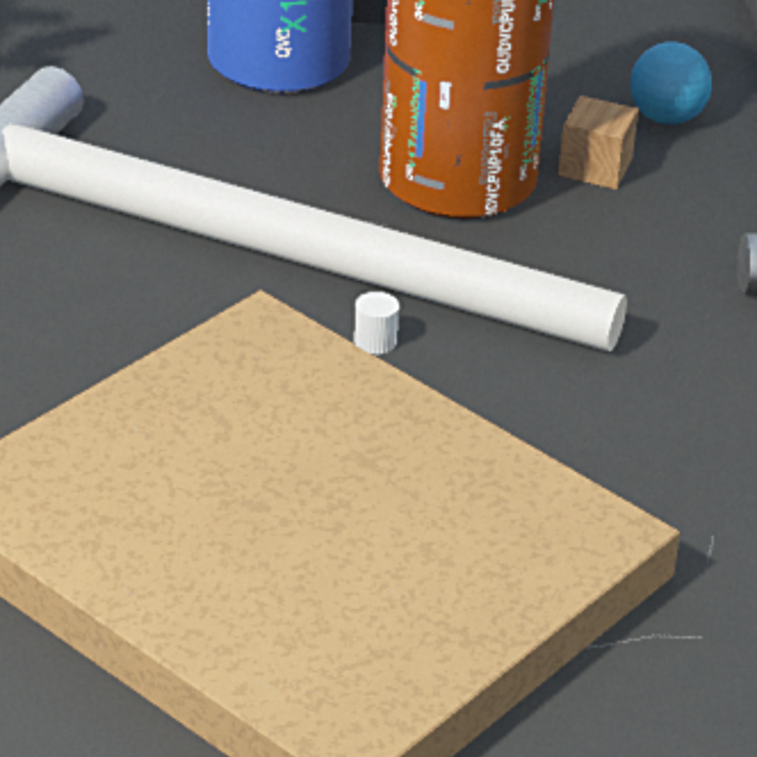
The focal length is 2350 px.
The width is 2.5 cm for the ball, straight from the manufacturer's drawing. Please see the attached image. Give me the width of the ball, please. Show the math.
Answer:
Physical span ≈ 2.5 cm (from the question)
Answer: 2.5 cm
